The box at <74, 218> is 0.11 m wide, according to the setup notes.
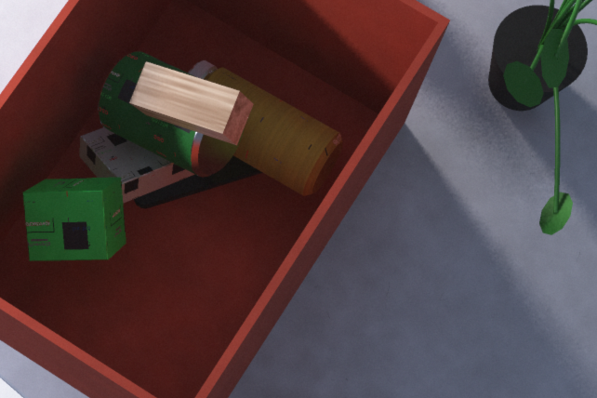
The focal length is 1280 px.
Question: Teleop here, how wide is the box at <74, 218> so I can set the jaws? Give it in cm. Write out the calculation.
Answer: True span = 11.0 cm (given)
No estimate is needed, so the answer is 11.0 cm.
